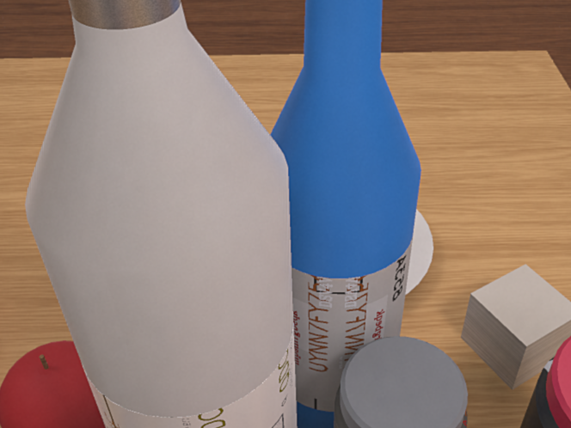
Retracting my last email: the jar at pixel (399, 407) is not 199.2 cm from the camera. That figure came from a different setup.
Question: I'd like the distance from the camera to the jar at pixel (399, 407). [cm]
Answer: 29.4

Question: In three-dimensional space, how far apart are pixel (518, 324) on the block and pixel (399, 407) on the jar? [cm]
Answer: 15.1

